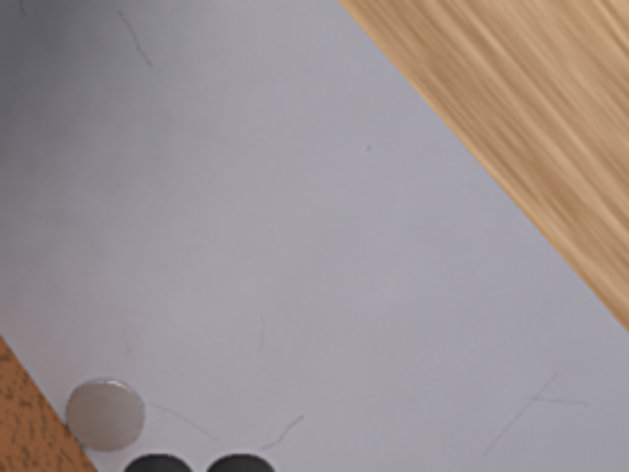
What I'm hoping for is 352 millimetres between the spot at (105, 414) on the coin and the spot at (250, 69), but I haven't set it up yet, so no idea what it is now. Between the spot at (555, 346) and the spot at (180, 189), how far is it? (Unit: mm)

101

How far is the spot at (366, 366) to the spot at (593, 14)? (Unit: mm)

99

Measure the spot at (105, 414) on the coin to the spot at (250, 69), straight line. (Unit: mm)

95

